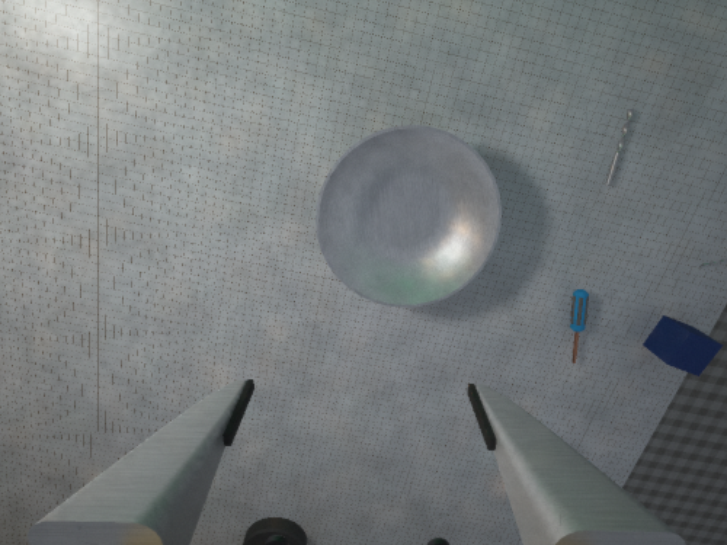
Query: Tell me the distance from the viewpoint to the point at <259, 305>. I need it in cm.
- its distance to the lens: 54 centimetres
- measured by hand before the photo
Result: 54 centimetres.
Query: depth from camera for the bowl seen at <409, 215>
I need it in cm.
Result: Around 49.5 centimetres.
